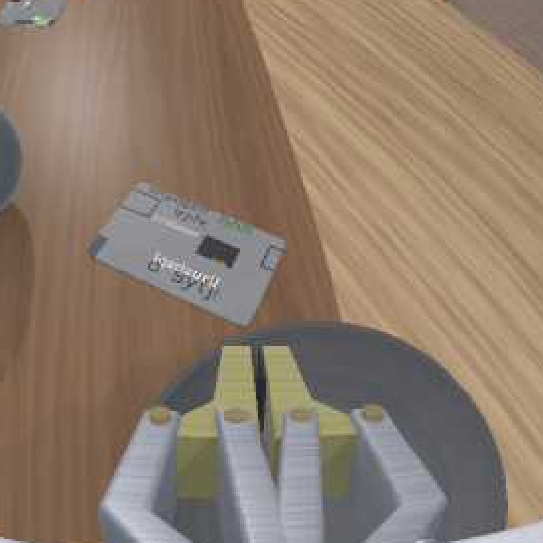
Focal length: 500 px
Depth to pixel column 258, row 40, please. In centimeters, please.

Pixel column 258, row 40 is at a depth of 36 centimeters.

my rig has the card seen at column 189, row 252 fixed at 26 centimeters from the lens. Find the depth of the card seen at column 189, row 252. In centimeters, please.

In camera coordinates, the card seen at column 189, row 252 has a depth of 26 centimeters.

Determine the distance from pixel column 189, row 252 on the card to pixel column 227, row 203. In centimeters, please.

From pixel column 189, row 252 on the card to pixel column 227, row 203 it is 4.1 centimeters.

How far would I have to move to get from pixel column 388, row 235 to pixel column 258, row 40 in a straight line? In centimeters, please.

In the real scene, pixel column 388, row 235 and pixel column 258, row 40 are separated by 20.8 centimeters, point to point.

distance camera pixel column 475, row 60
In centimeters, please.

In camera coordinates, pixel column 475, row 60 has a depth of 43.4 centimeters.

